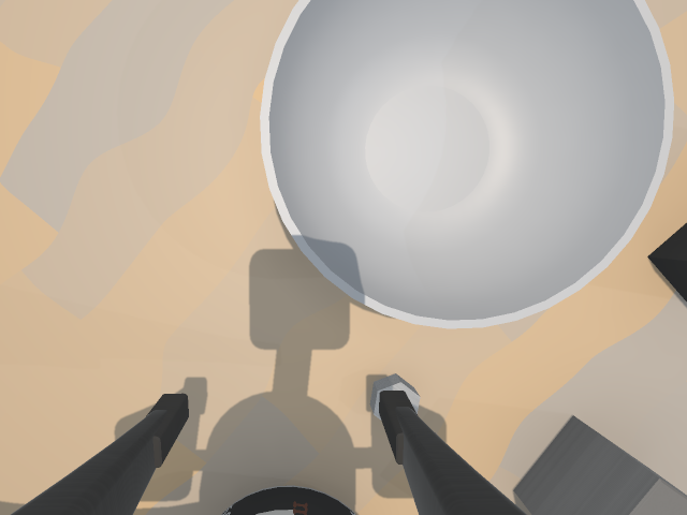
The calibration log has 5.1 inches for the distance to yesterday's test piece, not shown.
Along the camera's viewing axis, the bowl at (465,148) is 6.8 inches out.
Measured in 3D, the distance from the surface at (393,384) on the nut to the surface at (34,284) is 6.7 inches.
